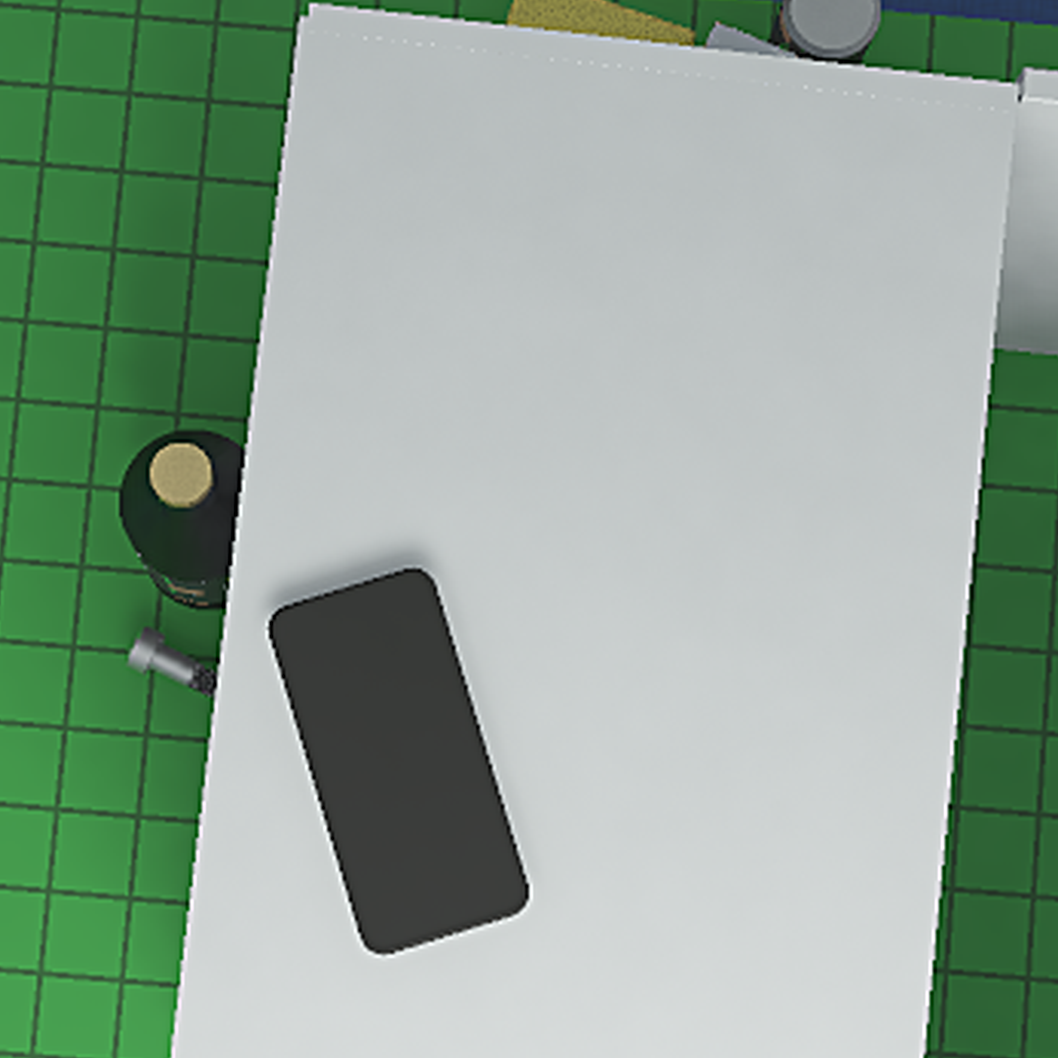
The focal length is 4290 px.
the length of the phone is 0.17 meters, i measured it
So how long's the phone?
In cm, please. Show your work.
Actual size = 17.0 cm (given)
So the length is 17.0 cm.
